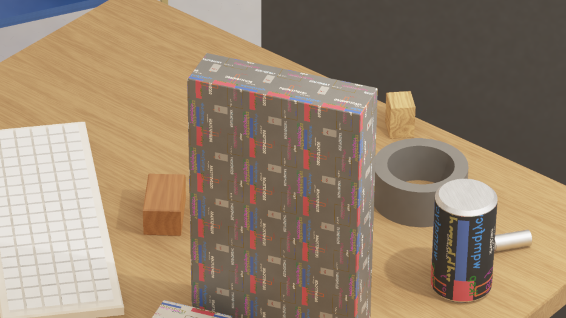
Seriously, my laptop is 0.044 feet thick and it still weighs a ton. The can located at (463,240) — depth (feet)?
Around 8.7 feet
